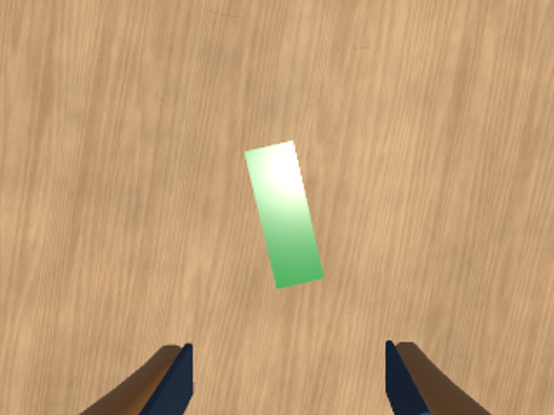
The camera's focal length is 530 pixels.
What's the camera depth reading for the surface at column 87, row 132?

35.8 centimeters

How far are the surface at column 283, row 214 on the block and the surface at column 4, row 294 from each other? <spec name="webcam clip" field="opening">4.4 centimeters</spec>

20.2 centimeters

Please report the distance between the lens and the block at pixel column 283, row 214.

31.6 centimeters

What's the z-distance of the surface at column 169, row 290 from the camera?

36.7 centimeters

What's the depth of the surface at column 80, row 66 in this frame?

35.4 centimeters

